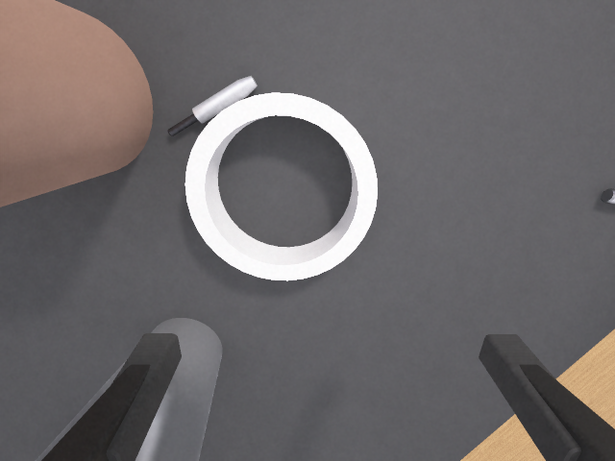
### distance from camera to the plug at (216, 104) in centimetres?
about 15.6 centimeters

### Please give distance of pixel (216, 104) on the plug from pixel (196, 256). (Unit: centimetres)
about 9.1 centimeters

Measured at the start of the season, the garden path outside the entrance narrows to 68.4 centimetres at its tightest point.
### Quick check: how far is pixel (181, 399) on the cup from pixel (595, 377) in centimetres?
about 194.2 centimeters

